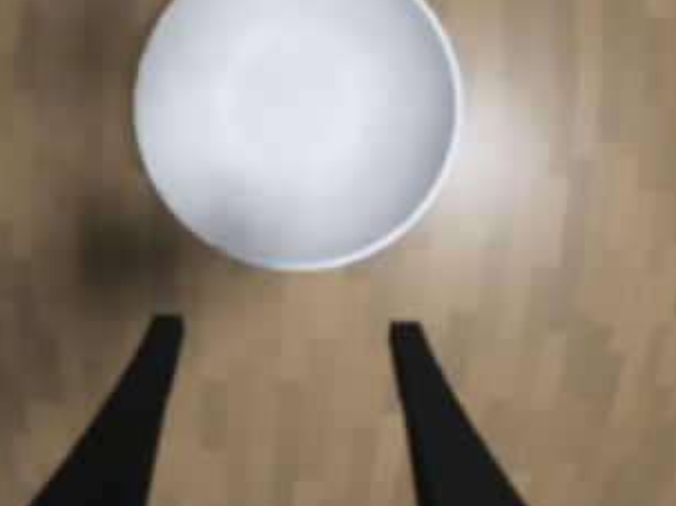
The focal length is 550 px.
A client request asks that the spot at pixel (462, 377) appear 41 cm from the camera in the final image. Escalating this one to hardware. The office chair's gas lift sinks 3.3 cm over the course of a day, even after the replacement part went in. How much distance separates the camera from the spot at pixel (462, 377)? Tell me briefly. Approximately 34 cm.
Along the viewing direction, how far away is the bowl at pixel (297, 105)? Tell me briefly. About 29 cm.
